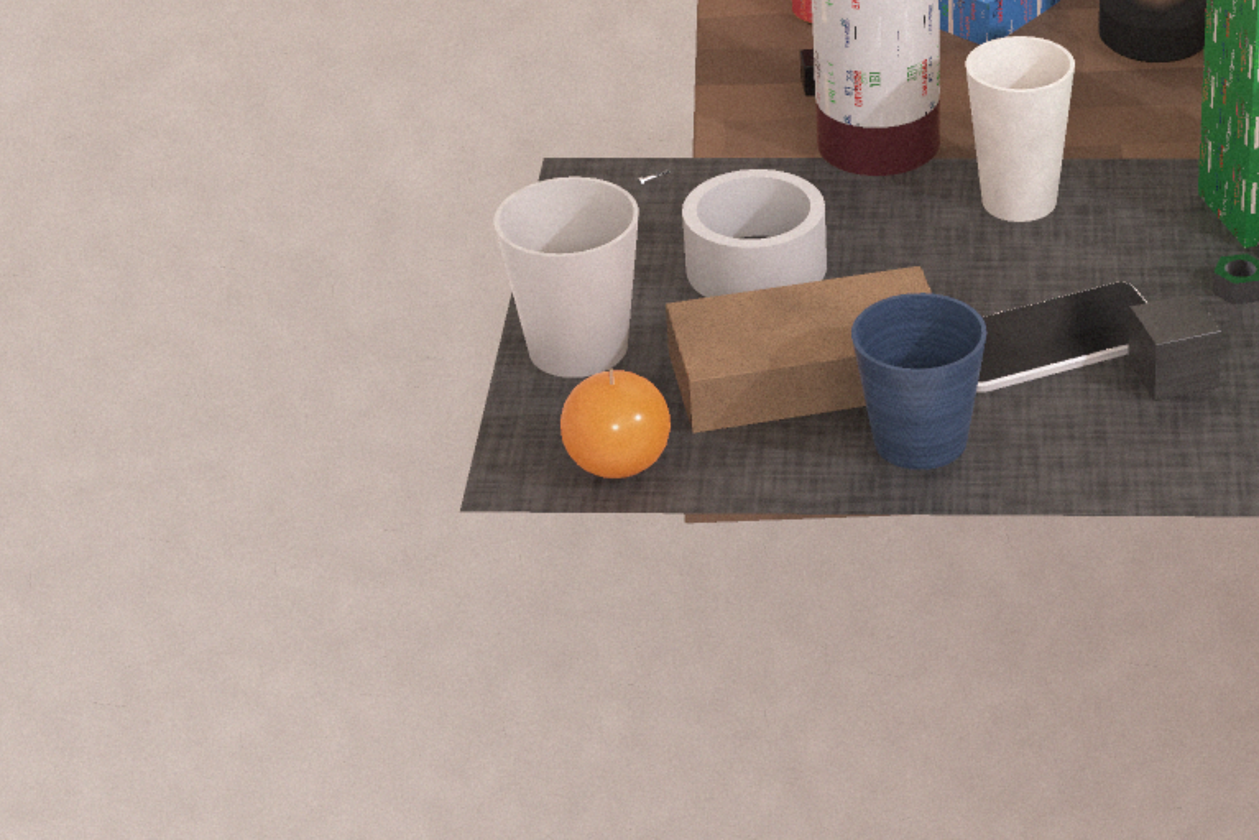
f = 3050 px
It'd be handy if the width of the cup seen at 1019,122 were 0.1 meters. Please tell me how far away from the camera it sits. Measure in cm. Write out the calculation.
True size ≈ 6.2 cm
Edges: (973, 129), (1065, 129)
Apparent size = 1065 − 973 = 92 px
Distance from the camera = focal length × true size / apparent size = 3050 × 6.2 / 92 = 205.5 cm
